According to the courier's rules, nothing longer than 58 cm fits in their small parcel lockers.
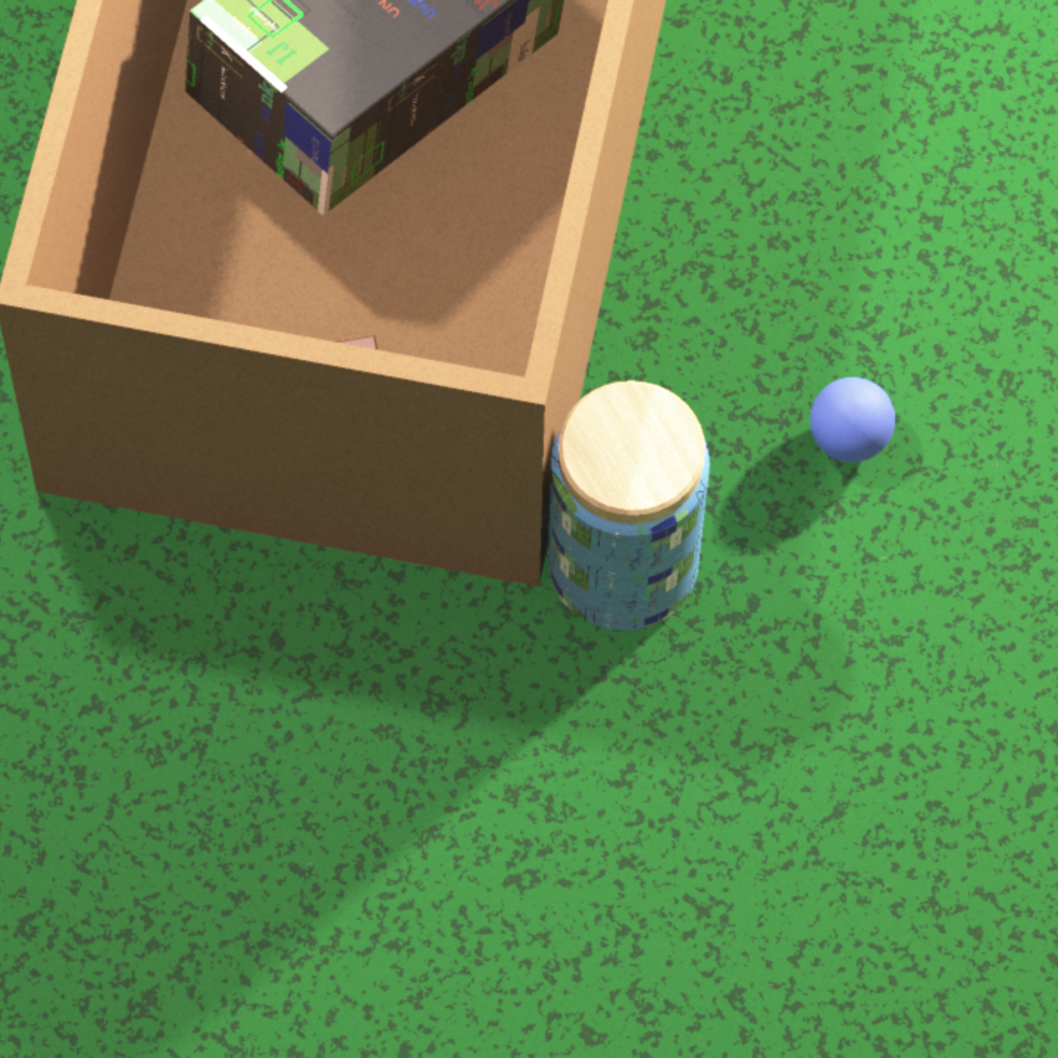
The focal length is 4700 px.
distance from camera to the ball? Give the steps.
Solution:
Real size ~ 4.2 cm
Endpoints: (822, 449), (882, 390)
Apparent size = sqrt((882 - 822)**2 + (449 - 390)**2) = 84 px
Depth = focal length * real size / apparent size = 4700 * 4.2 / 84 = 235.0 cm
